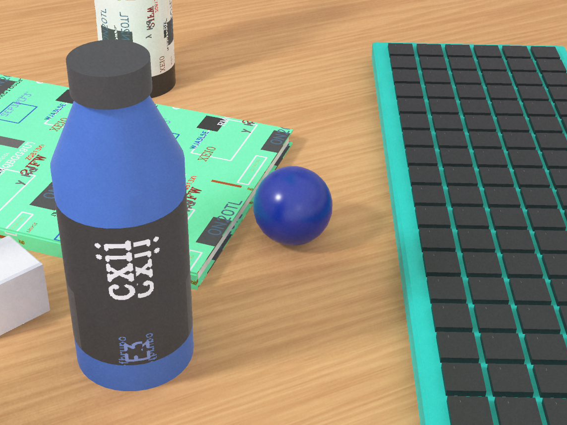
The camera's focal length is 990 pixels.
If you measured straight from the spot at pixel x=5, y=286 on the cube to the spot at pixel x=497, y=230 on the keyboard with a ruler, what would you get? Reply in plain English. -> Looks like 23.4 cm.
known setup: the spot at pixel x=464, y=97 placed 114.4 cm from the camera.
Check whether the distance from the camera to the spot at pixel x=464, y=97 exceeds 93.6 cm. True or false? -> true
